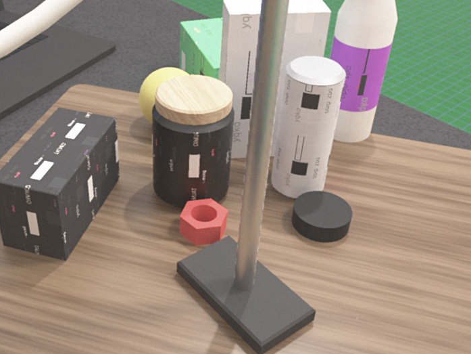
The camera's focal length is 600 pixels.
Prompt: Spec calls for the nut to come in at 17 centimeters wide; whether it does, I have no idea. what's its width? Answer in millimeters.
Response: 41

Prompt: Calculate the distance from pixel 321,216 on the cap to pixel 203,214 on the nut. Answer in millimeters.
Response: 109

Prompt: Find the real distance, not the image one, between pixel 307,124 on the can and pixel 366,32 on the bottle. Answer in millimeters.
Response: 137

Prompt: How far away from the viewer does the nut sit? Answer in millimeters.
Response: 558

